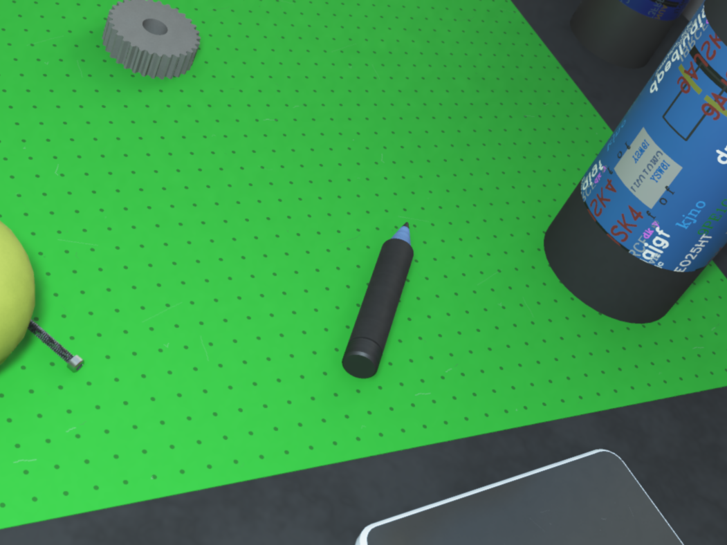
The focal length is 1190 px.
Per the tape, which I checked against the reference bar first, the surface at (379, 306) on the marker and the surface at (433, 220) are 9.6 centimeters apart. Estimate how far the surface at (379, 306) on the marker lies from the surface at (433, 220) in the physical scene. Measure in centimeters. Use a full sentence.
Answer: Going straight from the surface at (379, 306) on the marker to the surface at (433, 220) covers 9.6 centimeters.
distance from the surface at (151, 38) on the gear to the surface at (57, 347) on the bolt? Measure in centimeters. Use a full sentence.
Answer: The vector from the surface at (151, 38) on the gear to the surface at (57, 347) on the bolt has a length of 20.3 centimeters.
